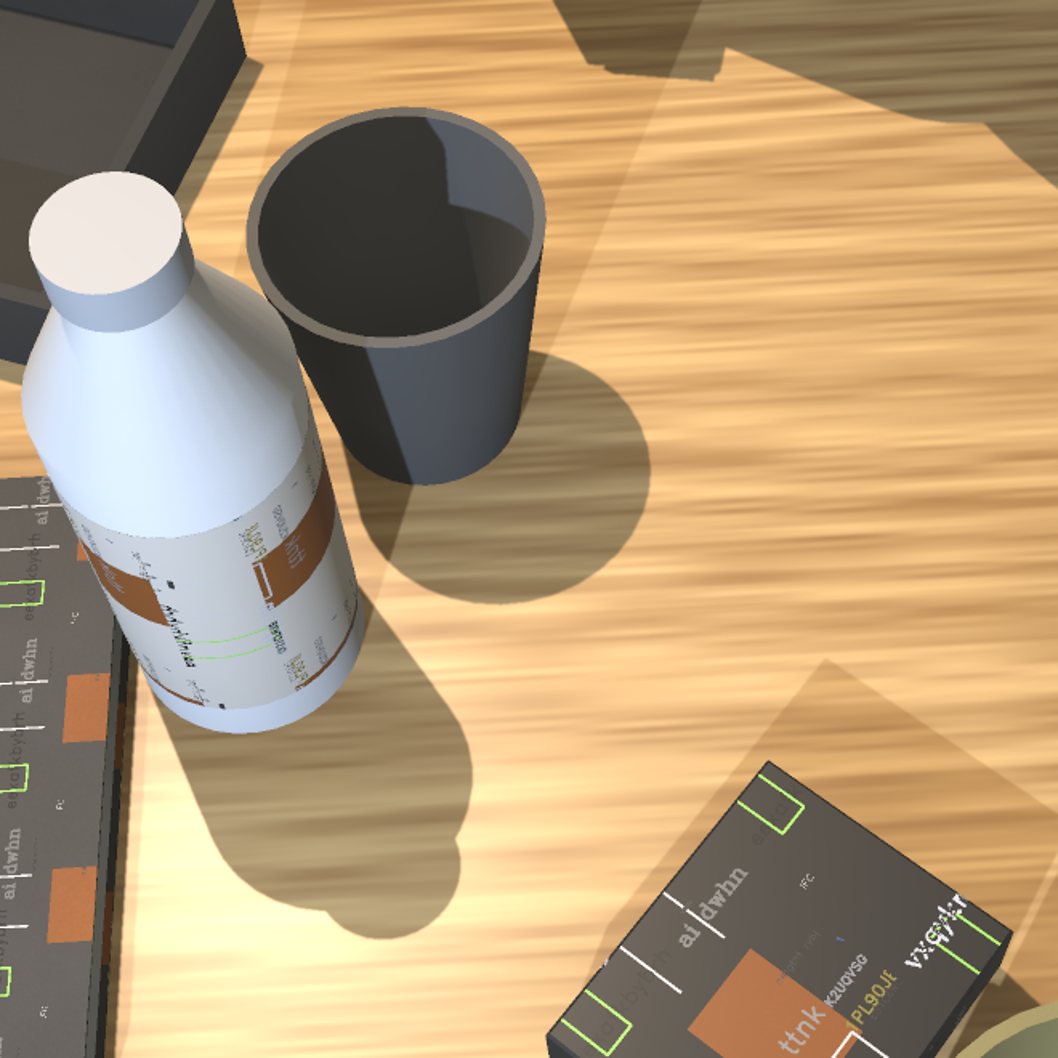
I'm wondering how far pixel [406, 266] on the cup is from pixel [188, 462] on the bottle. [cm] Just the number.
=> 15.7
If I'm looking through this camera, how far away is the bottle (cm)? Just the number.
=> 45.8
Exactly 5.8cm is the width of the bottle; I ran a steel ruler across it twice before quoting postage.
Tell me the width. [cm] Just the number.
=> 5.8
